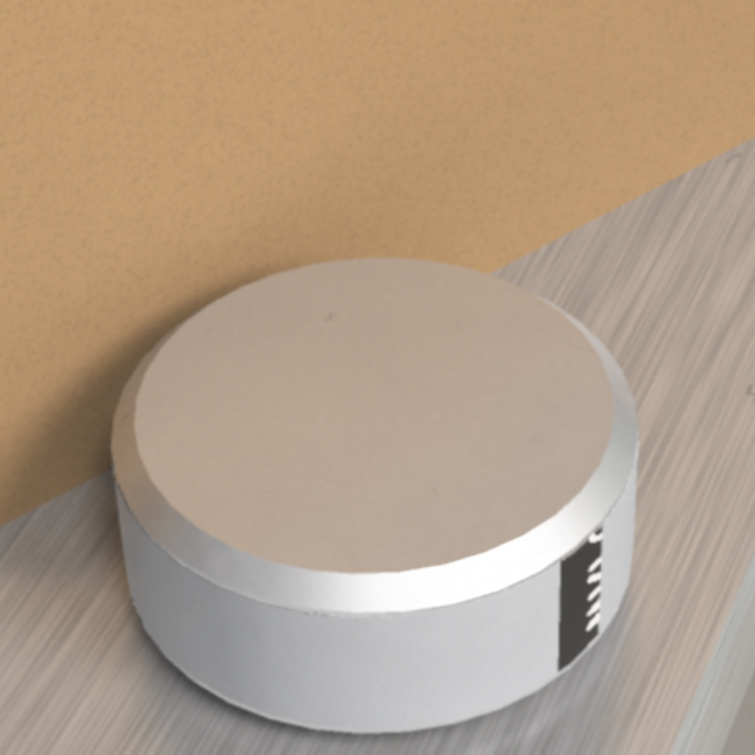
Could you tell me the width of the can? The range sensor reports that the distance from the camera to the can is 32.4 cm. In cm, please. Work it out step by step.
Depth ~ 32.4 cm (given)
Edges: (117, 495), (634, 495)
Size in the image = 634 - 117 = 517 px
Focal length ~ 2610 px
Real size = depth * size in the image / focal length = 32.4 * 517 / 2610 = 6.4 cm
